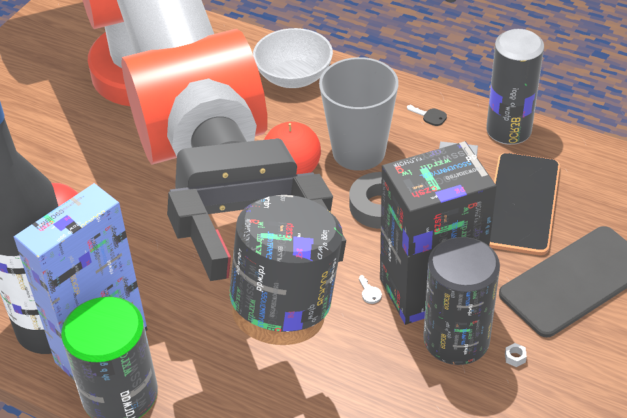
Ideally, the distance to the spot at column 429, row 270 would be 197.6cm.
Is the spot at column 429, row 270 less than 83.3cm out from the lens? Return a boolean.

false

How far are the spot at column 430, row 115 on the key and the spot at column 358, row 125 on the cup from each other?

15.1cm

